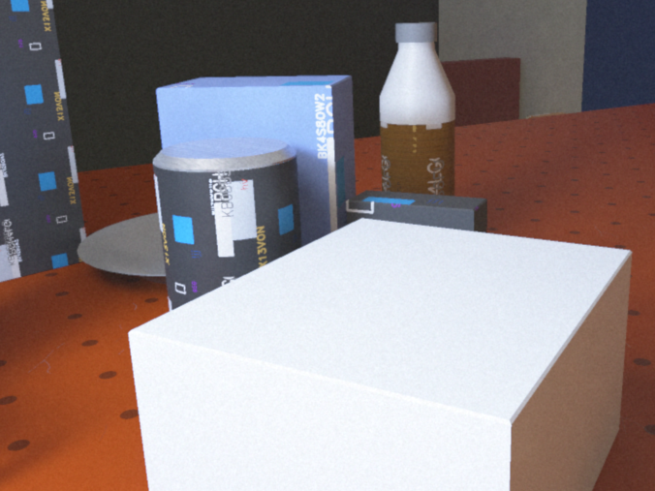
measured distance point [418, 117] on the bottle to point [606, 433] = 29.2 centimeters.
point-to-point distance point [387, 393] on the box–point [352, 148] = 25.9 centimeters.
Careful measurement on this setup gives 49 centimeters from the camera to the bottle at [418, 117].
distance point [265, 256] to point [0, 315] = 22.5 centimeters.
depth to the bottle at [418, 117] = 49 centimeters.
